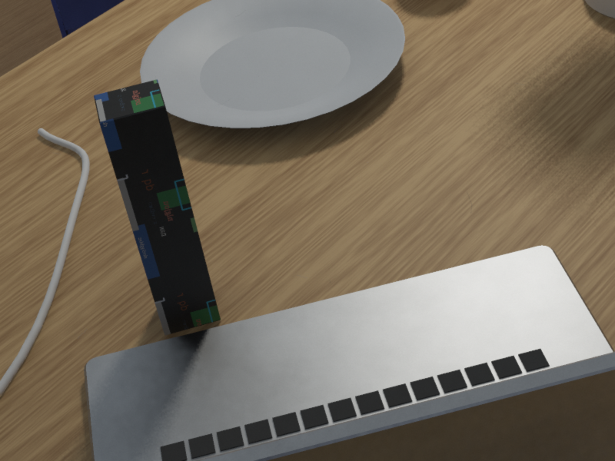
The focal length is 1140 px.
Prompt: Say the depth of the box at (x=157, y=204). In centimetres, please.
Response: 77 cm.

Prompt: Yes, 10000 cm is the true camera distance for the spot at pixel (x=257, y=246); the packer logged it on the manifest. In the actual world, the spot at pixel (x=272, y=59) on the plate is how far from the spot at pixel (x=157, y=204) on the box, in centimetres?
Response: 37.8 cm.

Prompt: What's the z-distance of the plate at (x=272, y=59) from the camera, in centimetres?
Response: 111.1 cm.

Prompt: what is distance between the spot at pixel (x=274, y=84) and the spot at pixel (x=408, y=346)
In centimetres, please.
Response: 37.5 cm.

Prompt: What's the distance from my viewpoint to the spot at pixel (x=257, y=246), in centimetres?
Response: It looks closer to 90.9 cm, so I'd double-check that 10000 cm.

